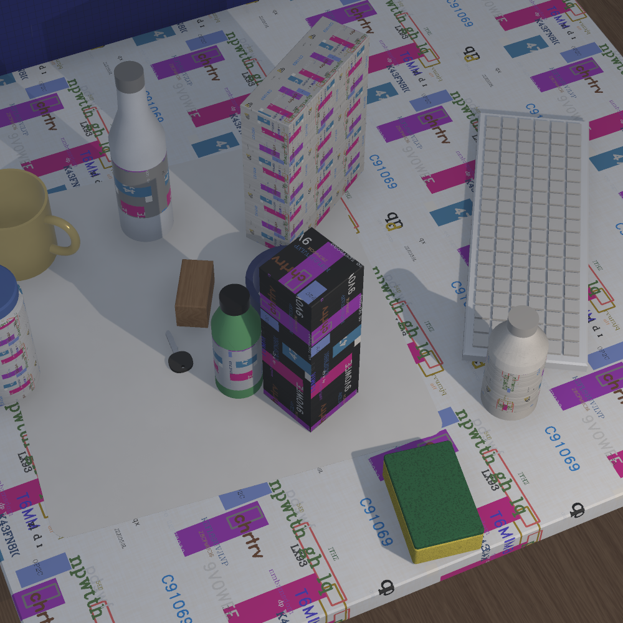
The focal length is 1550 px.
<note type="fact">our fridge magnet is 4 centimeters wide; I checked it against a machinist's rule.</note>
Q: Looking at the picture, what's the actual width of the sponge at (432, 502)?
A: 7 centimeters.
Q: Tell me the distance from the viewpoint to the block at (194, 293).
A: 164 centimeters.
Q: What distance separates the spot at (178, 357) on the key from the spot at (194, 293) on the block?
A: 7 centimeters.
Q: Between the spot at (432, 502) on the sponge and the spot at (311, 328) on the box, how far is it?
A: 21 centimeters.
